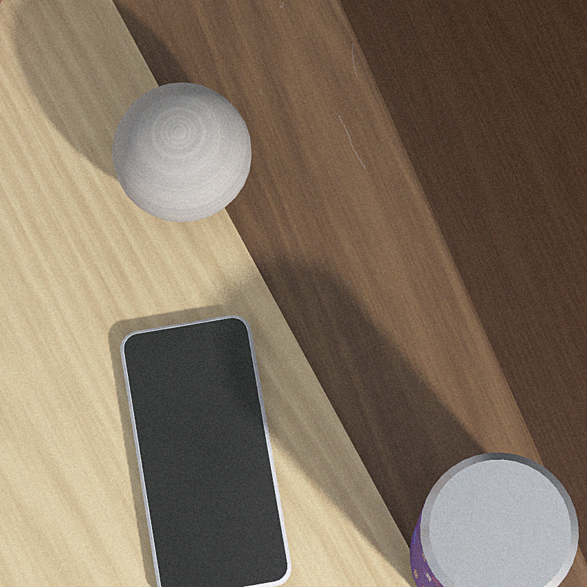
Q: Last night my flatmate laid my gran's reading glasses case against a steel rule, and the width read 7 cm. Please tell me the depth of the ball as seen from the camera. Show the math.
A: Actual span: about 7.1 cm
Opposite edges: (124, 114), (239, 191)
Span in pixels = sqrt((239 - 124)^2 + (191 - 114)^2) = 138 px
Focal length: about 2190 px
Distance = focal length * actual span / span in pixels = 2190 * 7.1 / 138 = 112.7 cm
